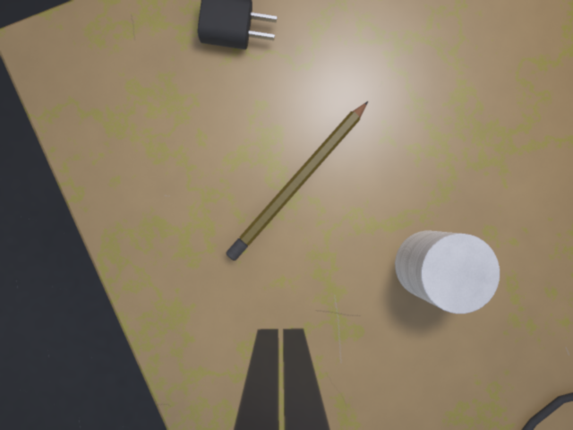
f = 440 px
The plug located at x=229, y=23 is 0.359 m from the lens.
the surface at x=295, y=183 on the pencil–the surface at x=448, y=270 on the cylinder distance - 0.14 m
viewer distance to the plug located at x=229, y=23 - 0.359 m
